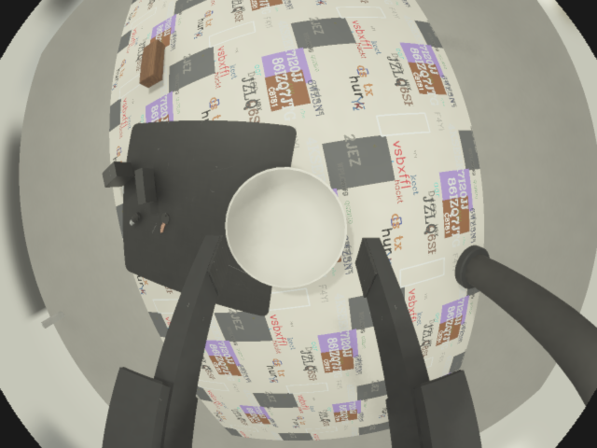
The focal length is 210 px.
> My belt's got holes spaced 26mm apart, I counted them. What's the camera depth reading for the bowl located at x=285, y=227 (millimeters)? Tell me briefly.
Around 340mm.
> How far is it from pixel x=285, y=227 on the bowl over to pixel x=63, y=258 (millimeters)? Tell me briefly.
Just about 2618mm.
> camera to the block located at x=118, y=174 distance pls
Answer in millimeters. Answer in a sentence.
I'd estimate 303mm.
